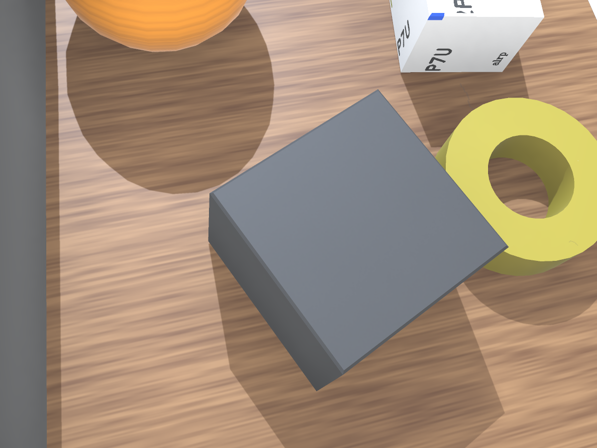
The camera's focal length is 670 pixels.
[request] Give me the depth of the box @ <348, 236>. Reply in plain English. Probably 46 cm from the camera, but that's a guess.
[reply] About 19.1 cm.
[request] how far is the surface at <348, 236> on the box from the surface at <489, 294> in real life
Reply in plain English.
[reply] approx 7.6 cm
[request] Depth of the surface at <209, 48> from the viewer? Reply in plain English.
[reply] 25.8 cm or so.
